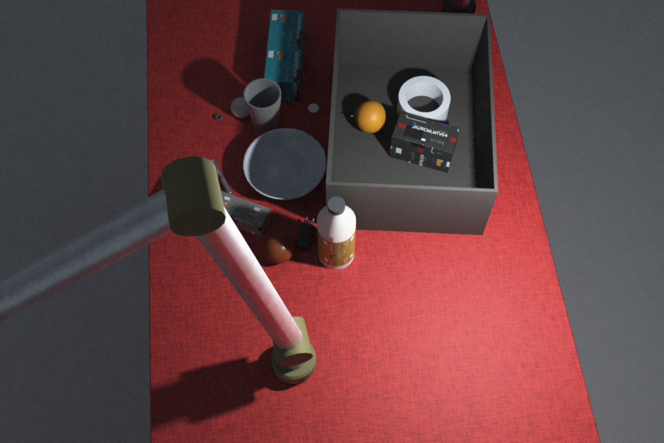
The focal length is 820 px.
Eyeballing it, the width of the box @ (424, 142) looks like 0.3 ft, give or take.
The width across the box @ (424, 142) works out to 0.4 ft.
